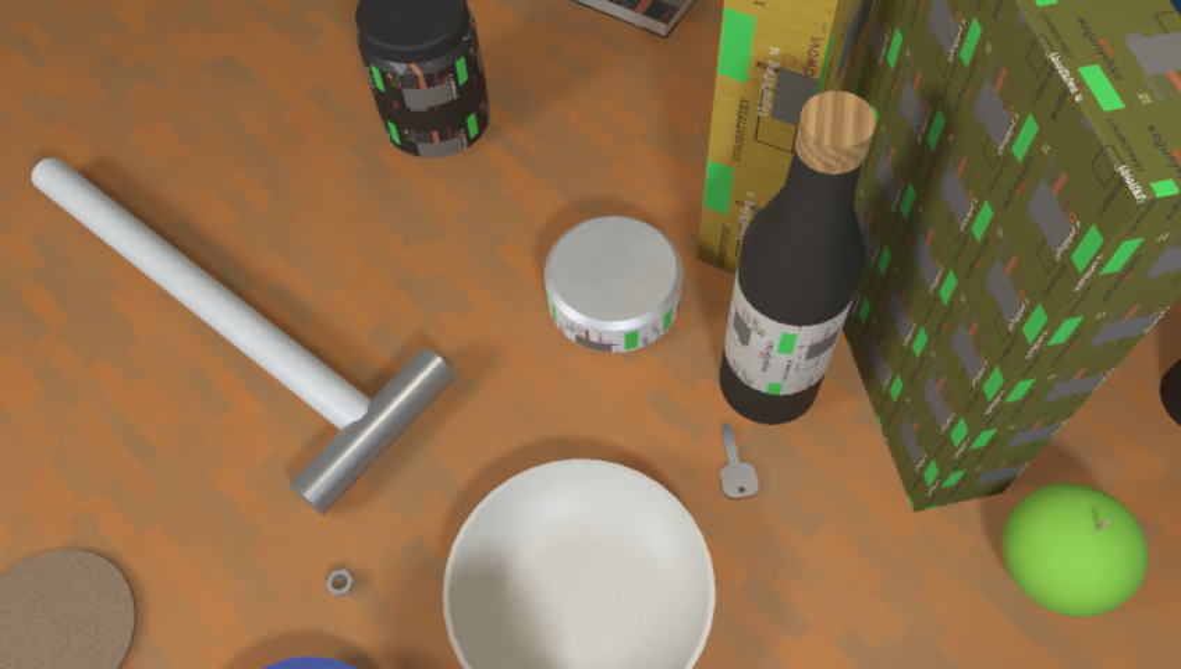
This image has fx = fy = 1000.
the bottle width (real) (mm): 58
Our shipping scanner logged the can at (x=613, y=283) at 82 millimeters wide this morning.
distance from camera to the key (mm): 575
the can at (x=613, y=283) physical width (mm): 82
